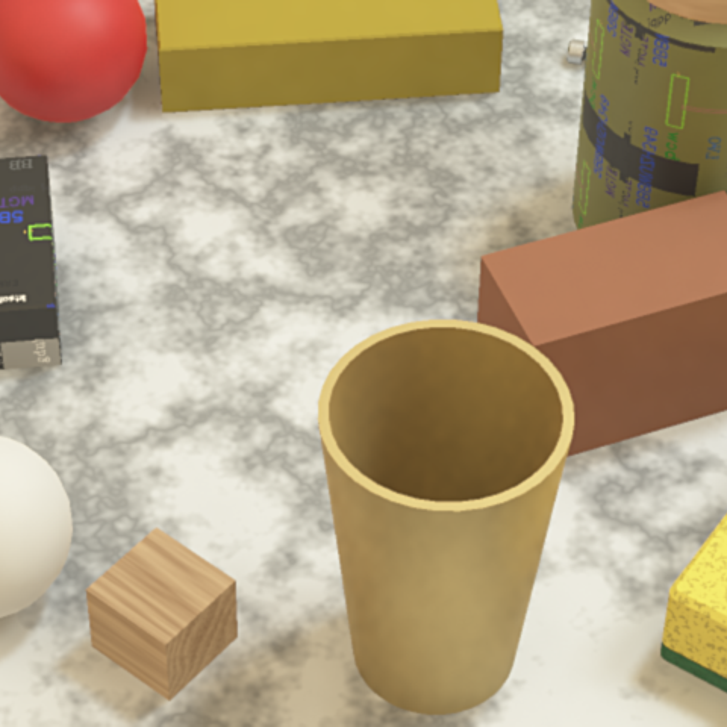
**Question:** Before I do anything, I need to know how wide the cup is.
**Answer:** 65 millimetres

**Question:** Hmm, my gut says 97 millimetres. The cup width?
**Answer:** 65 millimetres

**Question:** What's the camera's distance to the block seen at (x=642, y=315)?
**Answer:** 844 millimetres

